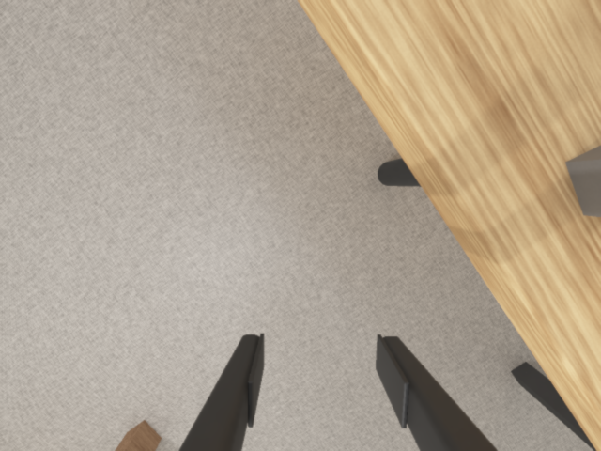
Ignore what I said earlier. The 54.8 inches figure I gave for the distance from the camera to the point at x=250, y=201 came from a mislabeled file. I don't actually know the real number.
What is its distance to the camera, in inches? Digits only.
41.2

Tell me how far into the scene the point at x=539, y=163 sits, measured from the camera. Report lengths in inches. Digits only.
4.6

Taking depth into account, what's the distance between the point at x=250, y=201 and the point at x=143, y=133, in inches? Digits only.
17.4

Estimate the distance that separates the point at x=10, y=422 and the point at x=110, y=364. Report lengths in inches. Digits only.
19.4

